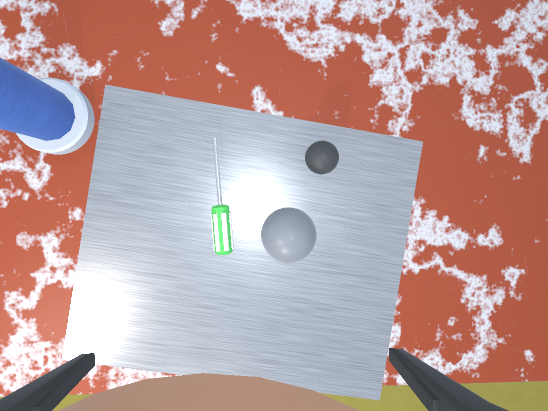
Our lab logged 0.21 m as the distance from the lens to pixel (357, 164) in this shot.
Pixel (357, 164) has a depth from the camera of 0.21 m.
